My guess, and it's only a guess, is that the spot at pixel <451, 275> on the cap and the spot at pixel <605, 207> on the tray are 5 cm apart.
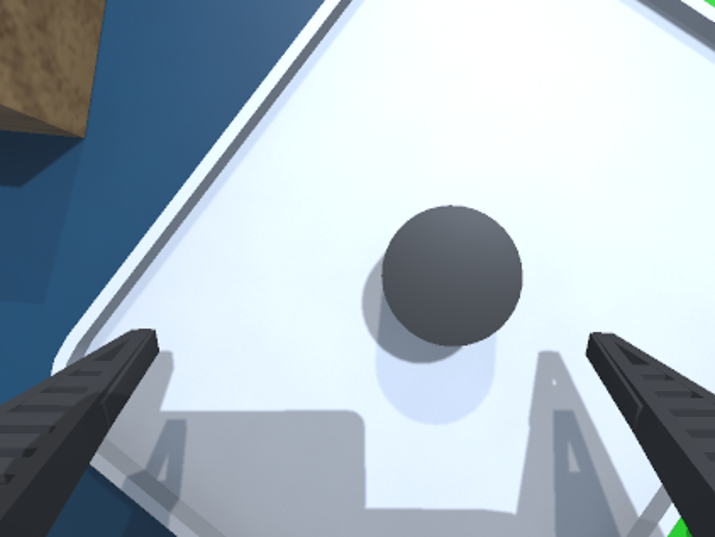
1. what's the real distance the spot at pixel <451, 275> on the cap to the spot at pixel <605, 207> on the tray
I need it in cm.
Close to 6 cm.
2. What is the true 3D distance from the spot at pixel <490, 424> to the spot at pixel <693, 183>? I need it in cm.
Around 10 cm, point to point.
